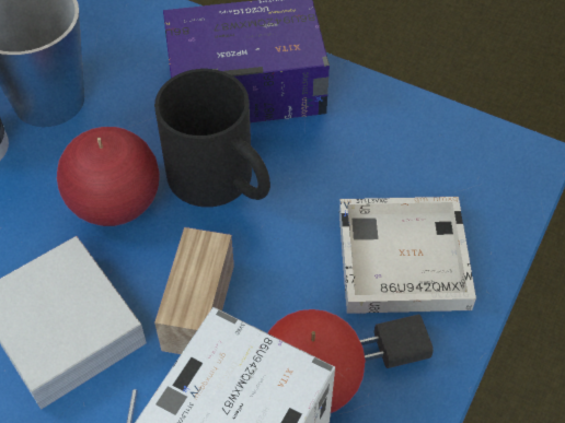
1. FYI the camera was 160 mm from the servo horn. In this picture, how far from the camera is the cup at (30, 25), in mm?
791 mm
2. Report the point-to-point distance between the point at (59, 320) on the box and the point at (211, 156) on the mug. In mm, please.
166 mm
